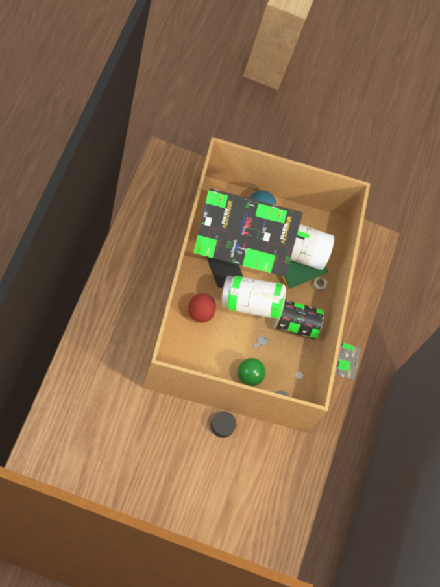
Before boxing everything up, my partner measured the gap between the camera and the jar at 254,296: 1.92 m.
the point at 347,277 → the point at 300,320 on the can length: 0.12 m
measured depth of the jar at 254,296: 1.92 m
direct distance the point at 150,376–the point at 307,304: 0.37 m
